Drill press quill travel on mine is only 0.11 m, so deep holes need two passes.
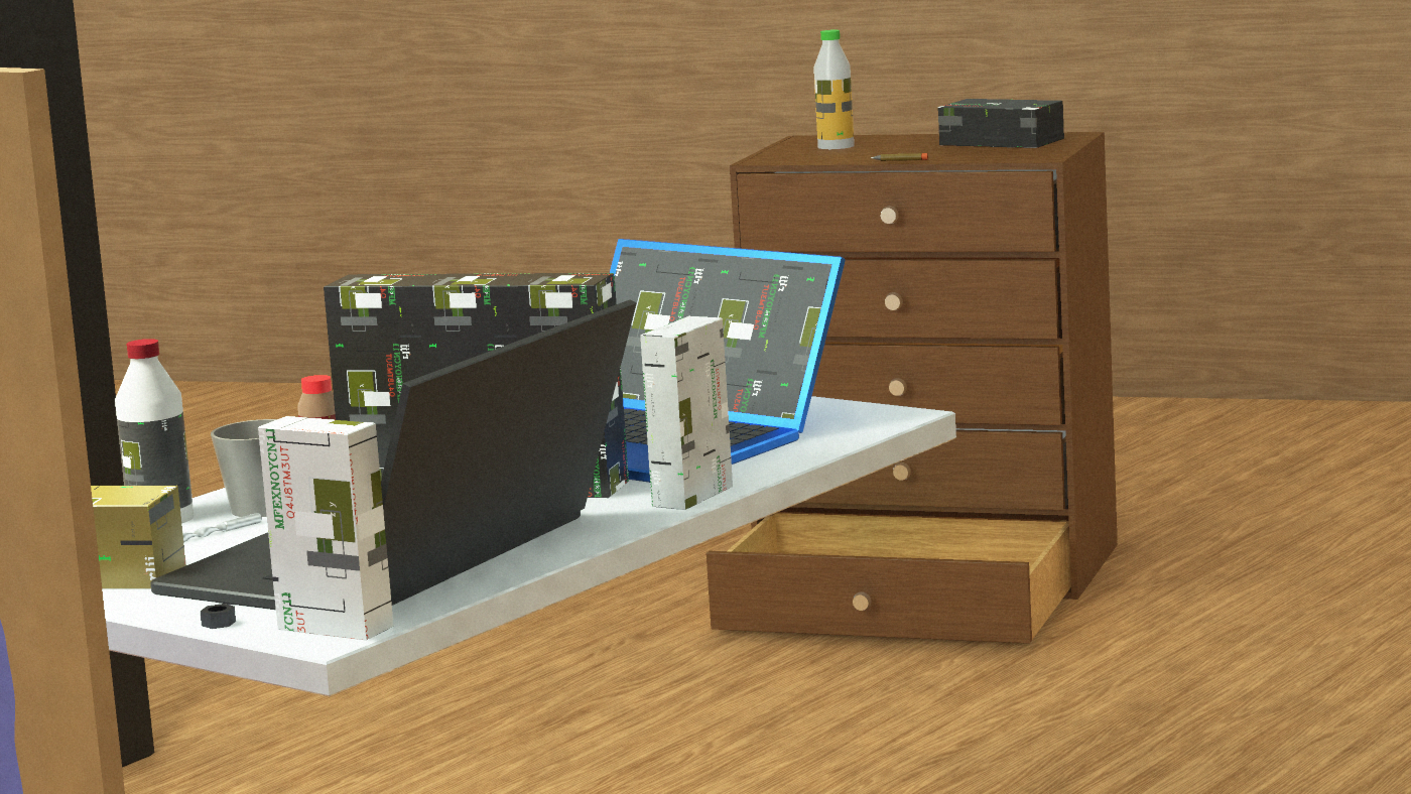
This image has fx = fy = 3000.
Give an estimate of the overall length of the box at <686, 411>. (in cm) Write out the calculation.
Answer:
Distance from the camera ≈ 282.8 cm
Edge pixels: (680, 320), (693, 505)
Size in the image = √((693 - 680)² + (505 - 320)²) = 185 px
Physical size = distance from the camera × size in the image / focal length = 282.8 × 185 / 3000 = 17.4 cm
